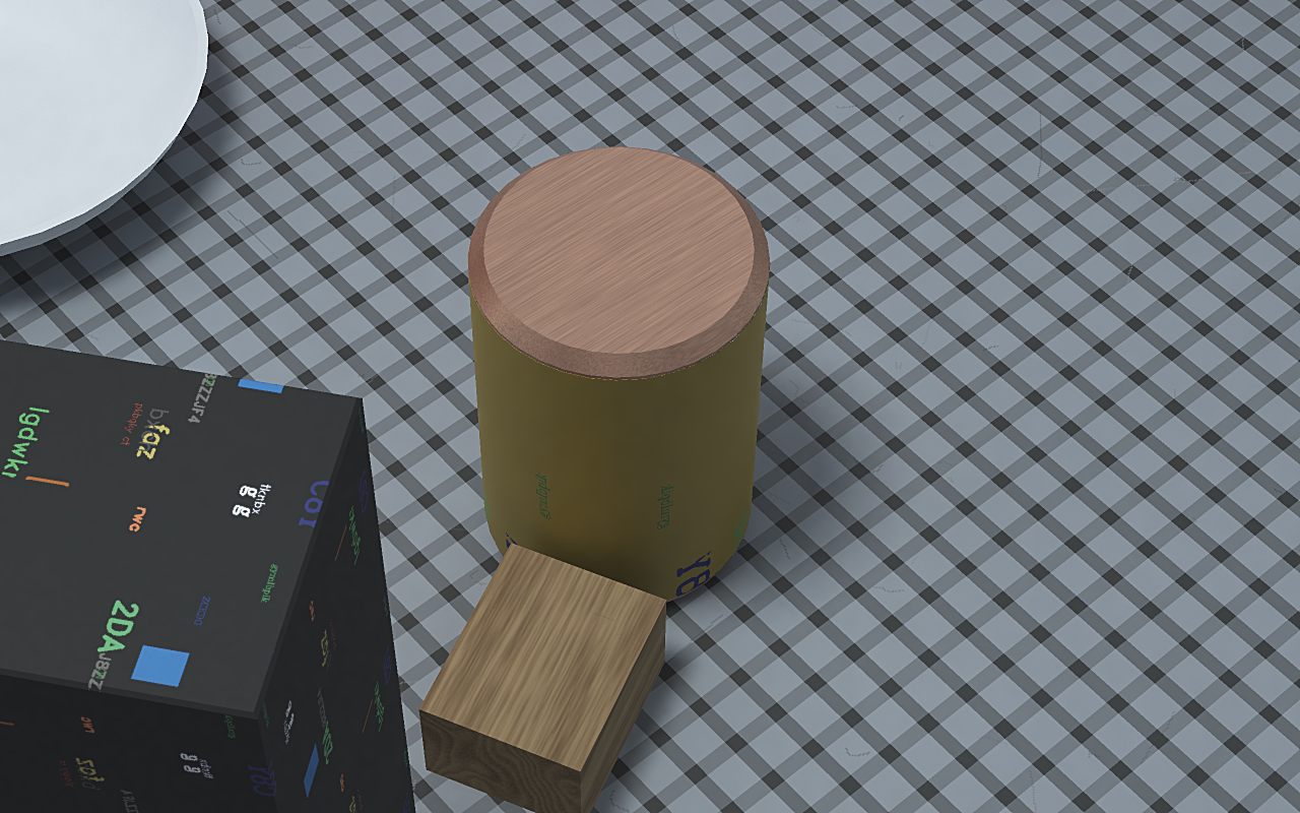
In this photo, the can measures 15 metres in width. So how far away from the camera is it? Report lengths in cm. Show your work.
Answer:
15 metres can't be right, so I'll go by the picture.
Physical size ≈ 7.2 cm
Endpoints: (474, 361), (760, 383)
Size in pixels = √((760 − 474)² + (383 − 361)²) = 287 px
Focal length ≈ 2530 px
Distance = focal length × physical size / size in pixels = 2530 × 7.2 / 287 = 63.5 cm
